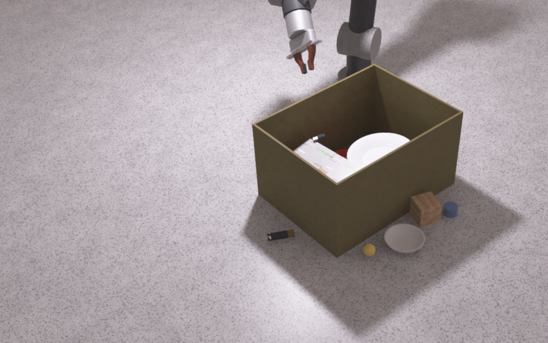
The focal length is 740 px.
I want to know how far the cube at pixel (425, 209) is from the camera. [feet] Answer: 5.7
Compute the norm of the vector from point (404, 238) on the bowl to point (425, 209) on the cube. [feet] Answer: 0.3
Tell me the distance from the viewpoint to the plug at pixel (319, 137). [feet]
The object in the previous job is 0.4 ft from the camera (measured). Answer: 6
